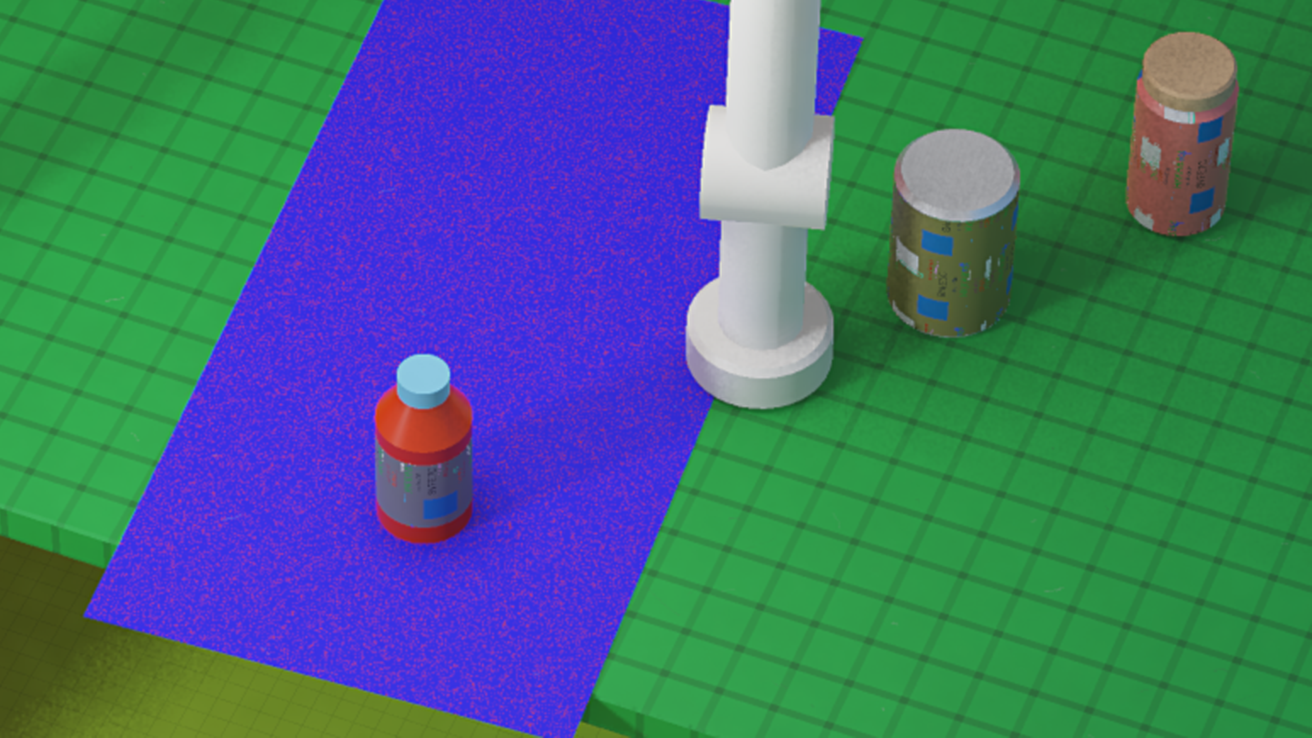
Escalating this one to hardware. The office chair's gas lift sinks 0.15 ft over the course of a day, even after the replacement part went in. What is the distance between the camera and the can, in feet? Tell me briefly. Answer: 13 ft.
